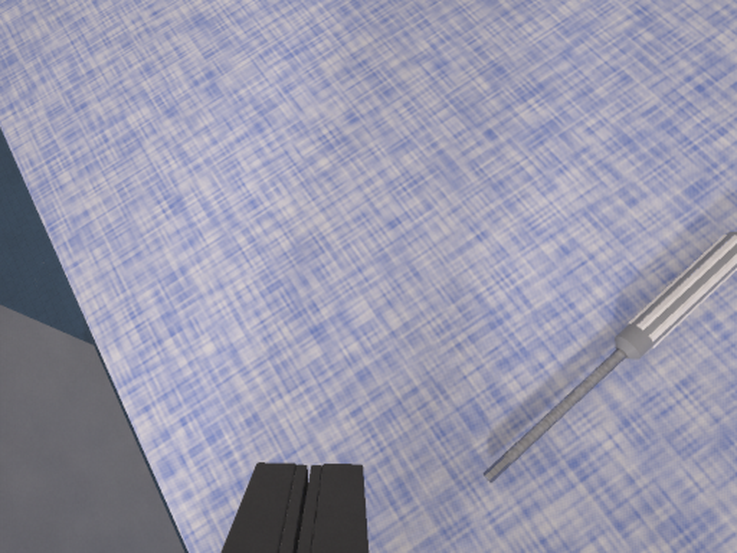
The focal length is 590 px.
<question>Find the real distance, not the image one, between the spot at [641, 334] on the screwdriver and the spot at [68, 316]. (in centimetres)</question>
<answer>About 118 cm.</answer>
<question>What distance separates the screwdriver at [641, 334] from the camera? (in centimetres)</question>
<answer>Looks like 22 cm.</answer>
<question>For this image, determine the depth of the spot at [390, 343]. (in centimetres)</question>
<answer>It's about 24.6 cm away.</answer>
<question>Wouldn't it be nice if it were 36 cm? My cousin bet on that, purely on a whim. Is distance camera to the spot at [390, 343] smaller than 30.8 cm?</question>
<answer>yep</answer>
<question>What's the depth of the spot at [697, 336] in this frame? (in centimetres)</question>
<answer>Its depth is about 22.8 cm.</answer>
